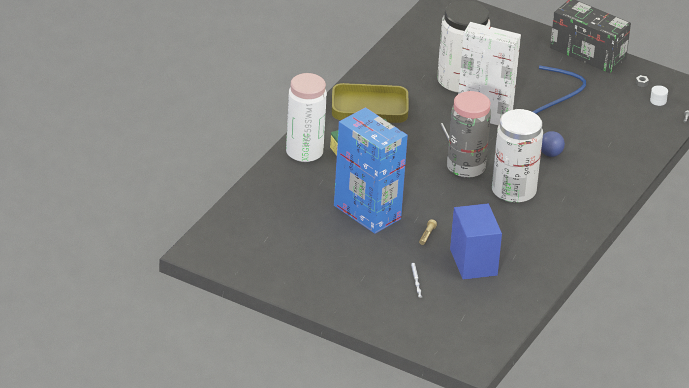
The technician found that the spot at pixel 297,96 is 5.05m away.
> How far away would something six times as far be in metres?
30.3m
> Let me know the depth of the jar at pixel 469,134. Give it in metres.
5.05m
